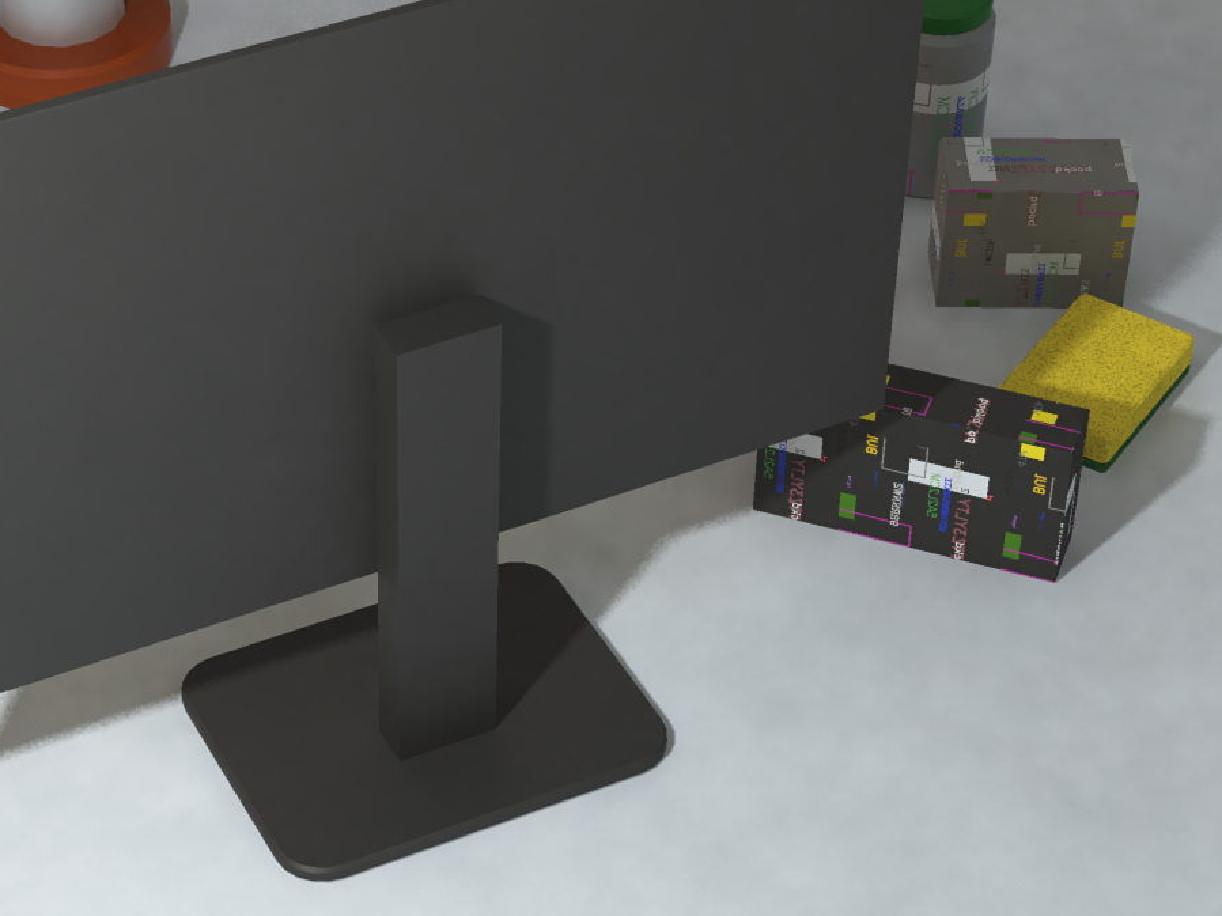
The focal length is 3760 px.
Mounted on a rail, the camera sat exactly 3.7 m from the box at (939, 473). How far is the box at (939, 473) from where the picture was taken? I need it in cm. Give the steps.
Distance from the camera: about 370.0 cm, as given
There's nothing to calculate: the depth is 370.0 cm.
